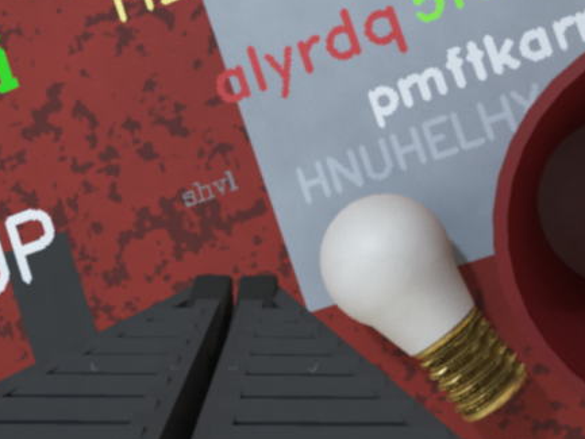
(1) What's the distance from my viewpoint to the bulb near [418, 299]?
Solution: Approximately 0.212m
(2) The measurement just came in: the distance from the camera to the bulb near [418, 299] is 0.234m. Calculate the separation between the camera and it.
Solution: 0.234m
